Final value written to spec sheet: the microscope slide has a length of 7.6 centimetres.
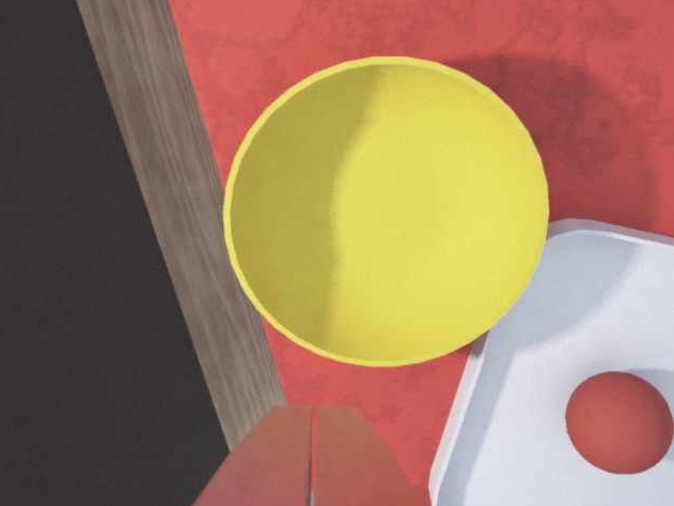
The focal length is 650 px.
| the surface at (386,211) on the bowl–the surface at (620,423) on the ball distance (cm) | 16.7 |
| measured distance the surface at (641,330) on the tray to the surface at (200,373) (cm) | 96 |
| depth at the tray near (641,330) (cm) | 38.2 |
